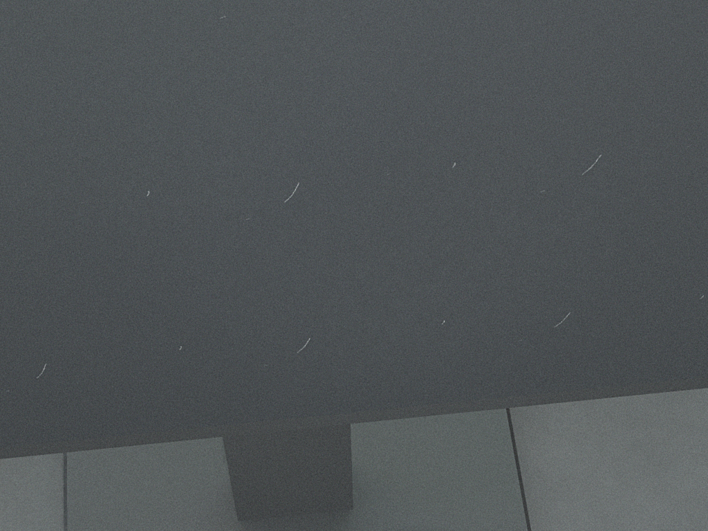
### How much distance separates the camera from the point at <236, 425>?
64 cm

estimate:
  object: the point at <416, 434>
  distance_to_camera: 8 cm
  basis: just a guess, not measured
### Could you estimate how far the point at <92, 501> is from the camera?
75 cm

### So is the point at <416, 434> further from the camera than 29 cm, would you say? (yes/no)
yes

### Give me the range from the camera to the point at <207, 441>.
77 cm

